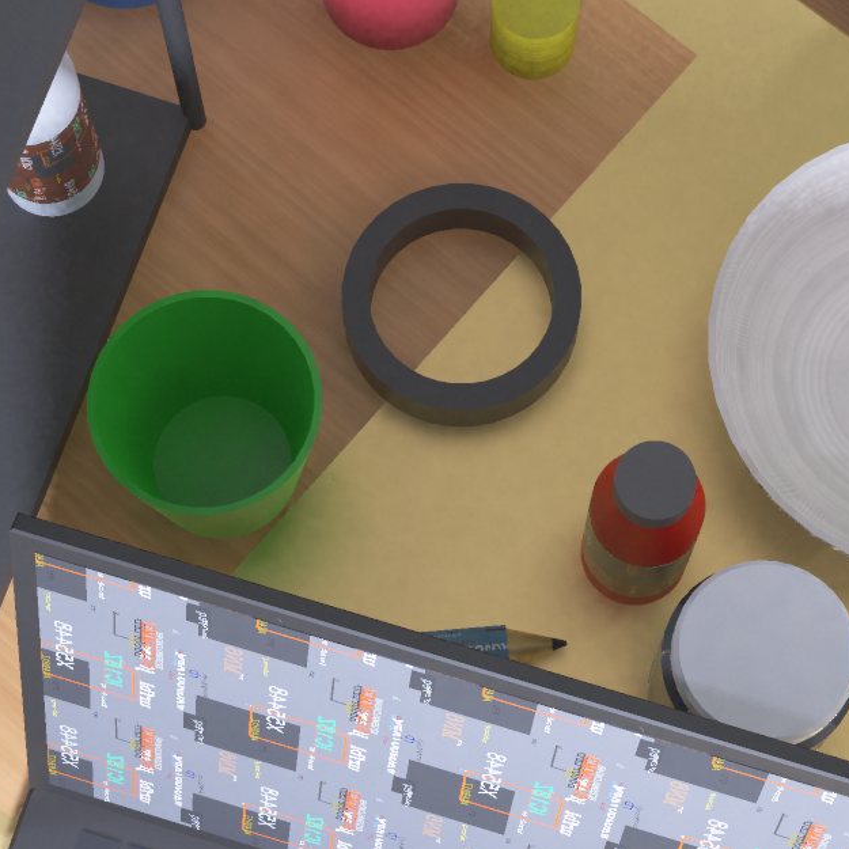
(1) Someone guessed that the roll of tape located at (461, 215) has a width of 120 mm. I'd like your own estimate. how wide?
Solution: Probably around 98 mm.
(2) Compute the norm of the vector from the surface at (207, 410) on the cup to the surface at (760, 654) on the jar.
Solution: The distance is about 261 mm.
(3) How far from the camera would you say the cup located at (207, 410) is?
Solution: About 1087 mm.
